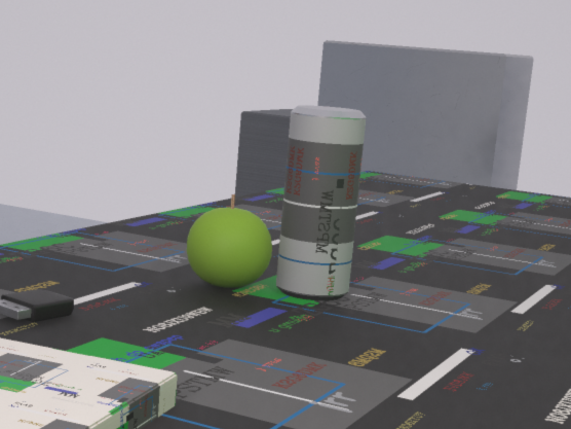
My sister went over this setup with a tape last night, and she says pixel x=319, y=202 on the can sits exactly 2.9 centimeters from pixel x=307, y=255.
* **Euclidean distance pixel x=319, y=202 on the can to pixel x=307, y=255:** 2.9 centimeters
